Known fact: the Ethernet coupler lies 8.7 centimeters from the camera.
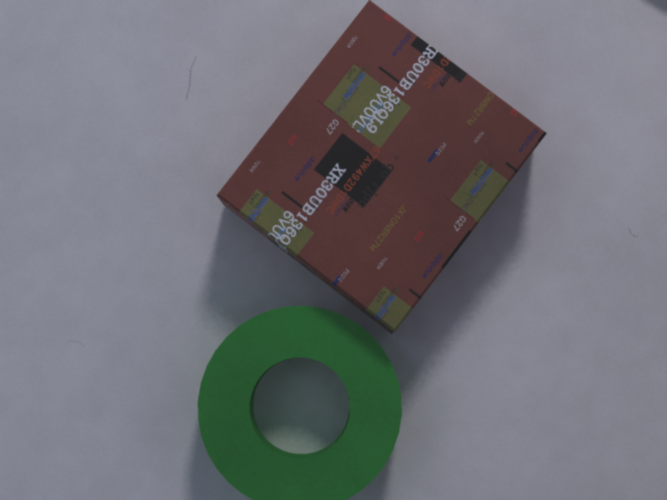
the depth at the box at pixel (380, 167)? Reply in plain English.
The distance from the camera to the box at pixel (380, 167) is 39.4 centimeters.

